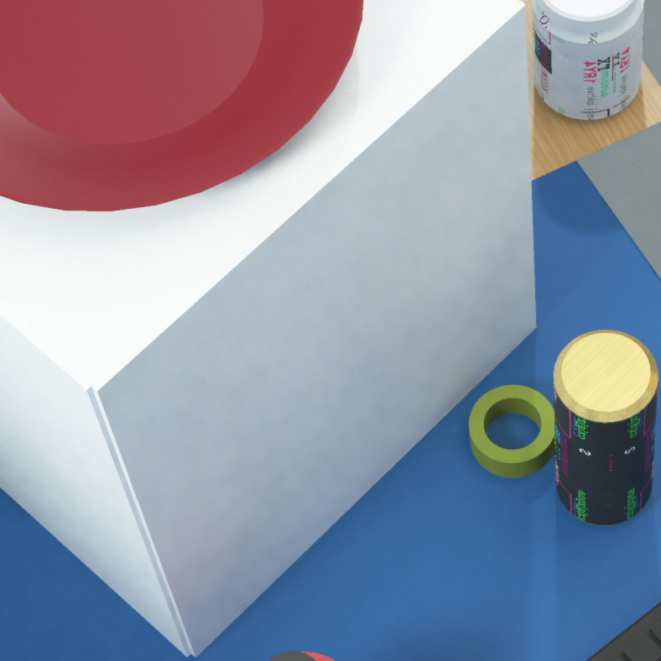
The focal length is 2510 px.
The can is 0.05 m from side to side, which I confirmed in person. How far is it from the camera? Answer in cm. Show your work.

True size ≈ 5.0 cm (given)
Opposite edges: (554, 427), (654, 427)
Size in the image = 654 - 554 = 100 px
Depth = focal length * true size / size in the image = 2510 * 5.0 / 100 = 125.5 cm
